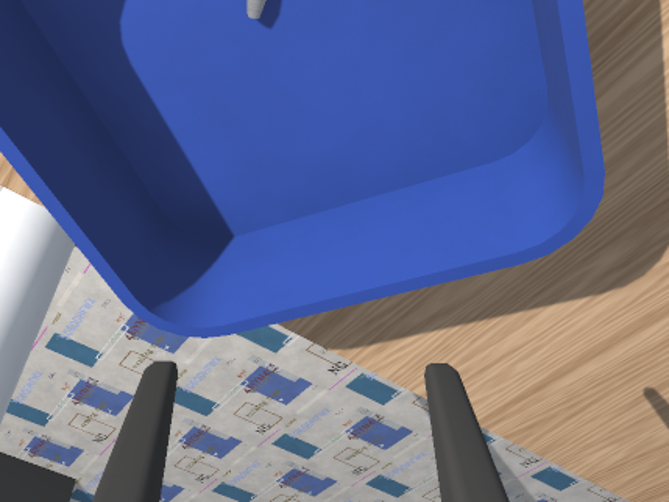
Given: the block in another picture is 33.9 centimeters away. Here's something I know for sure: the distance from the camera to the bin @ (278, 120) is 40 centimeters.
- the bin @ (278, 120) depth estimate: 40 centimeters
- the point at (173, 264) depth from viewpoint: 42.8 centimeters
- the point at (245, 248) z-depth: 44.4 centimeters
